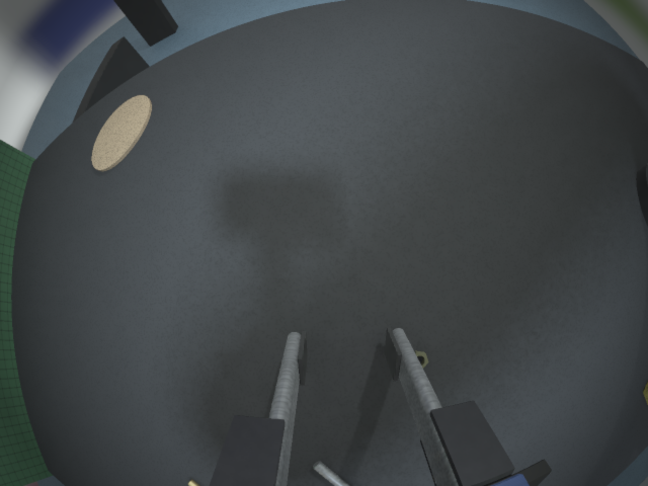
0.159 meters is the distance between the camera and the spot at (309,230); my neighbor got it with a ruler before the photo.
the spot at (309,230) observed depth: 0.159 meters.
